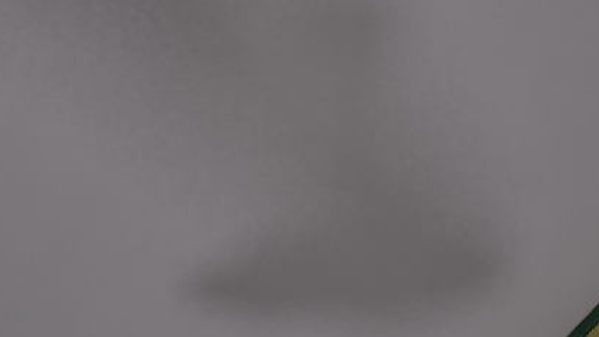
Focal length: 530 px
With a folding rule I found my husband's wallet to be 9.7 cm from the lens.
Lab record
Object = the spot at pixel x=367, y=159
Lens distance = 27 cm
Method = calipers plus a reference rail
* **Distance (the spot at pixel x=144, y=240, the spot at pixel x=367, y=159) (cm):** 12
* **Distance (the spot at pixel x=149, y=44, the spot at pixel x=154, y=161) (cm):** 5.4
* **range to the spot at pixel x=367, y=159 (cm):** 27
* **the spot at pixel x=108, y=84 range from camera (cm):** 23.7
